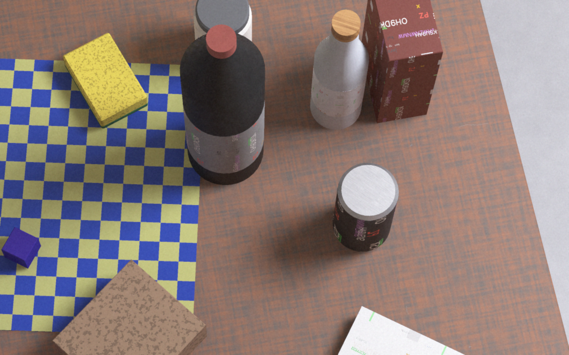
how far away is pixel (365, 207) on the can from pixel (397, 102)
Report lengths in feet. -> Around 0.6 ft.
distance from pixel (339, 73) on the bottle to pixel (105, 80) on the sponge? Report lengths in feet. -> Around 1 ft.
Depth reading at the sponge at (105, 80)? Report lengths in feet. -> Around 6.4 ft.
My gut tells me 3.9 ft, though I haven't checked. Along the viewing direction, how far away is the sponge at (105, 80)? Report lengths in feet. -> Around 6.4 ft.
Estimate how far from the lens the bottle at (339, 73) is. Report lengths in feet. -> Around 6 ft.
